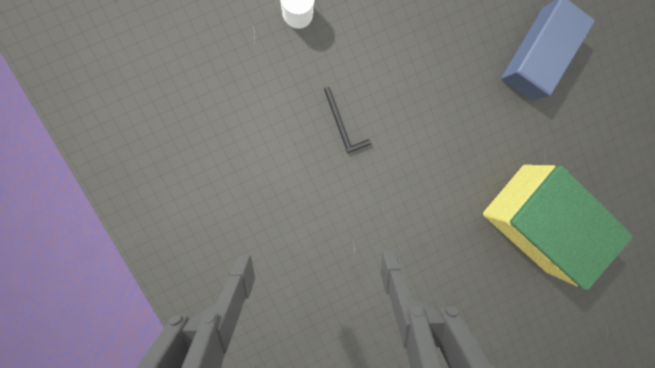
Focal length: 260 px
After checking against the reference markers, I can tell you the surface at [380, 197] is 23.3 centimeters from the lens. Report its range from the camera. The scene depth at the surface at [380, 197] is 23.3 centimeters.
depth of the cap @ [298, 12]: The camera is separated from the cap @ [298, 12] by 19.2 centimeters.
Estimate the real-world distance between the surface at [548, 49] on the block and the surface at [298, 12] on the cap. In the real scene, the surface at [548, 49] on the block and the surface at [298, 12] on the cap are separated by 20.2 centimeters, point to point.
